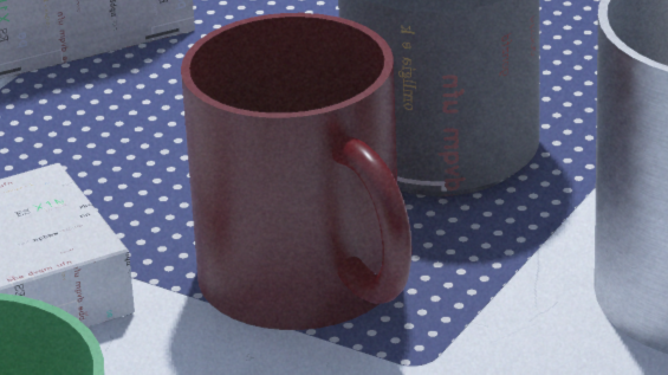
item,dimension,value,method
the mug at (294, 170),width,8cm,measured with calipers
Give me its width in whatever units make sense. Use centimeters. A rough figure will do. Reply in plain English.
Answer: Edge to edge, the mug at (294, 170) spans 8cm.
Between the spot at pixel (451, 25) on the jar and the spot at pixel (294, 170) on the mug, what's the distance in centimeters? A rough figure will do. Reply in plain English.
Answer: Straight-line distance, the spot at pixel (451, 25) on the jar to the spot at pixel (294, 170) on the mug: 11cm.
